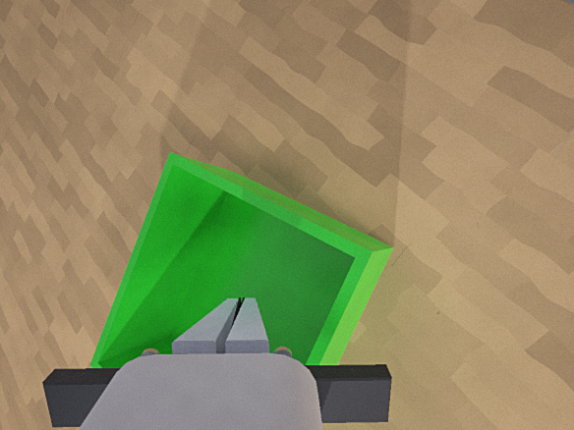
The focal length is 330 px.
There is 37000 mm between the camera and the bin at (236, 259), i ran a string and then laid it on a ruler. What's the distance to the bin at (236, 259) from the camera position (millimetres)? It looks closer to 199 mm, so I'd double-check that 37000 mm.
